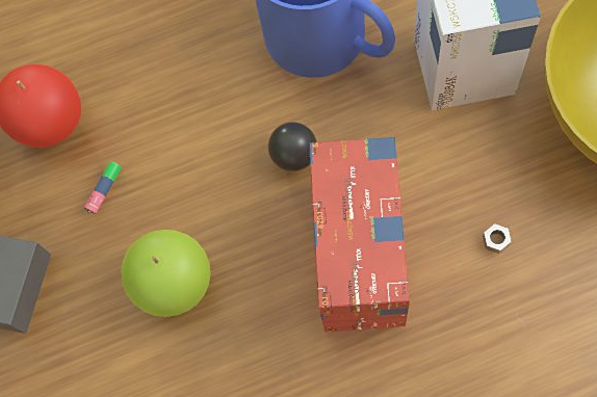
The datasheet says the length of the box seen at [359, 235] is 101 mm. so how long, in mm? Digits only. 101
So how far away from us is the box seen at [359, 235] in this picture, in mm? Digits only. 447
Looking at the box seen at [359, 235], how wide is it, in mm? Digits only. 45
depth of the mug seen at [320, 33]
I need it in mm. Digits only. 493
